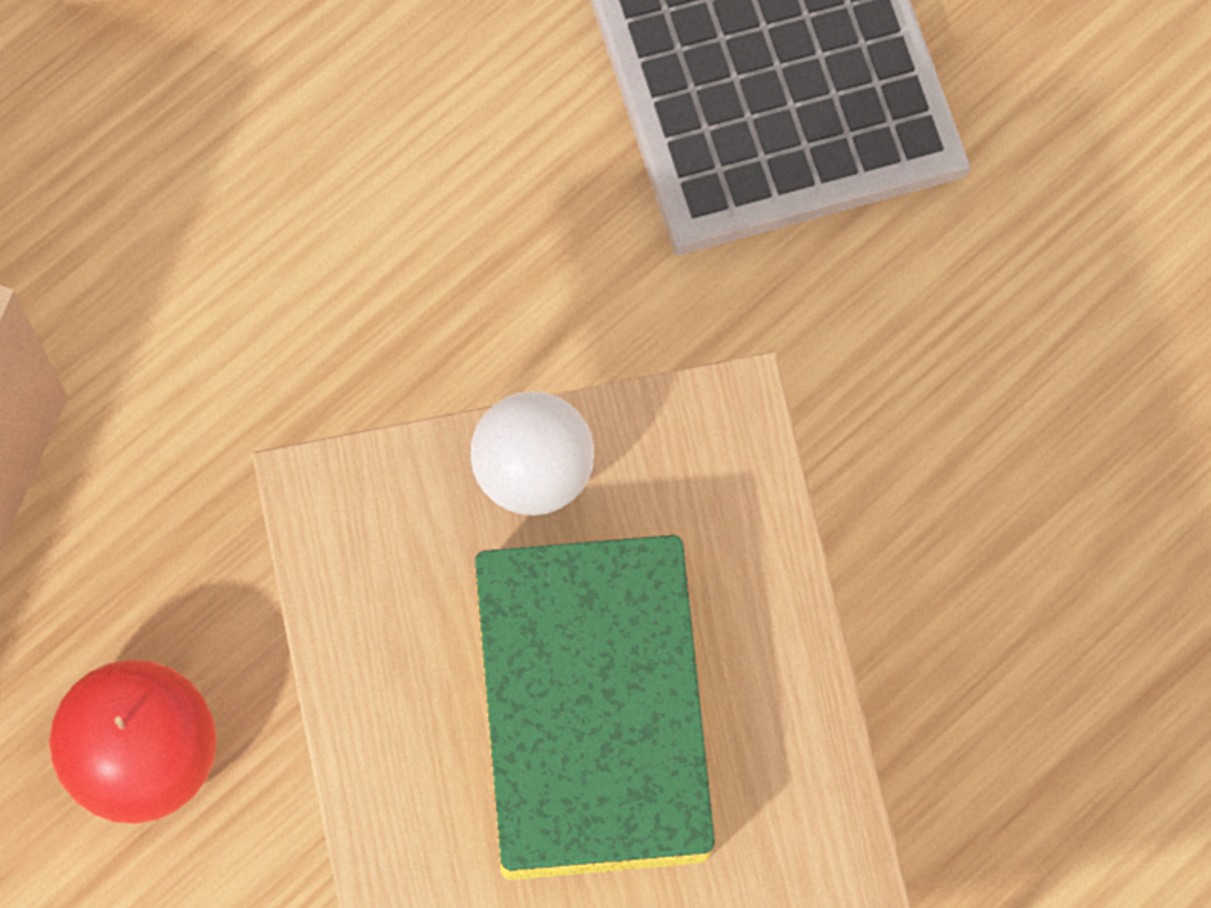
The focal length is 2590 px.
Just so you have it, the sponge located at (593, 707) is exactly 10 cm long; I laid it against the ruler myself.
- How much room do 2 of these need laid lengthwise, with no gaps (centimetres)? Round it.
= 20
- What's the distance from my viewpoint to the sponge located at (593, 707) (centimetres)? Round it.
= 77
